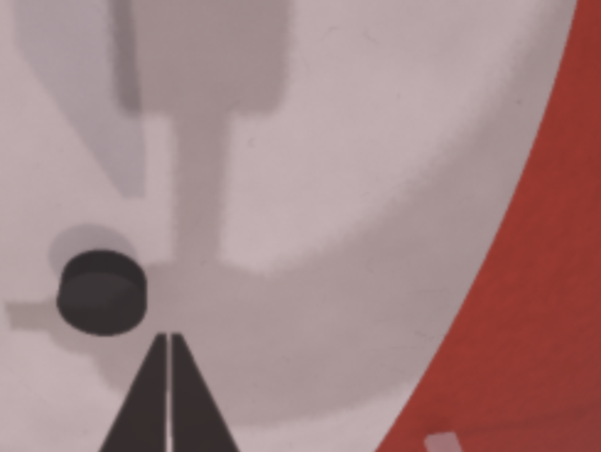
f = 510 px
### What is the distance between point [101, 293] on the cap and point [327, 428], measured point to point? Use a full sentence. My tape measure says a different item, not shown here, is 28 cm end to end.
Taking depth into account, point [101, 293] on the cap and point [327, 428] are 14.5 cm apart.

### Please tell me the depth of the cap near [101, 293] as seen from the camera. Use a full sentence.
The z-distance from the camera to the cap near [101, 293] is 14.5 cm.

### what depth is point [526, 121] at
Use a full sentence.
The camera is separated from point [526, 121] by 15.9 cm.

